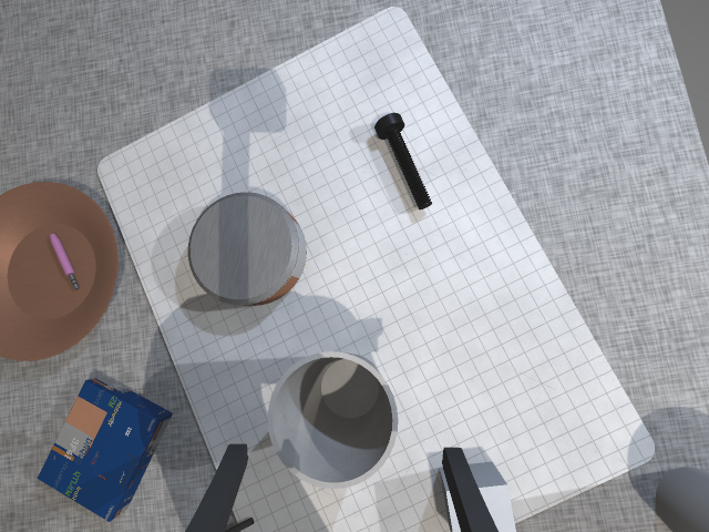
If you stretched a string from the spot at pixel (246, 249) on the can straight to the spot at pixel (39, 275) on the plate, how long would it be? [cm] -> 19.7
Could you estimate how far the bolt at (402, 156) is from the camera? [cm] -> 30.2
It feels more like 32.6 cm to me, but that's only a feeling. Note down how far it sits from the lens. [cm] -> 30.2
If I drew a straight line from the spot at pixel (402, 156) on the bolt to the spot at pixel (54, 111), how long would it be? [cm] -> 32.3
